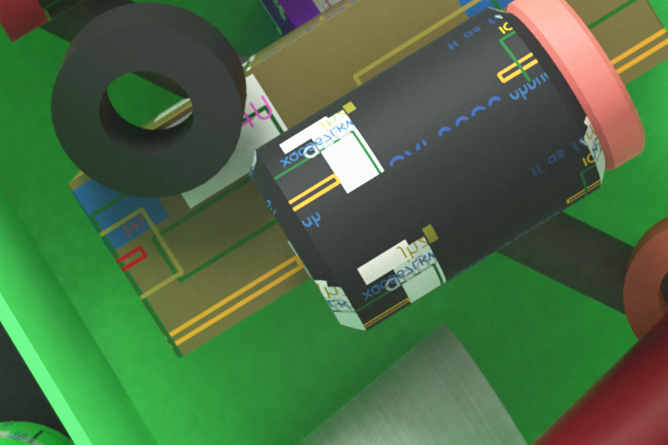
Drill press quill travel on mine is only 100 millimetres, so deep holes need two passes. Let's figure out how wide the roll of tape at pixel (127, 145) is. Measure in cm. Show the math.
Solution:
Depth ≈ 68.1 cm
Opposite edges: (59, 69), (240, 130)
Apparent span = √((240 - 59)² + (130 - 69)²) = 191 px
Focal length ≈ 2030 px
Real span = depth × apparent span / focal length = 68.1 × 191 / 2030 = 6.4 cm
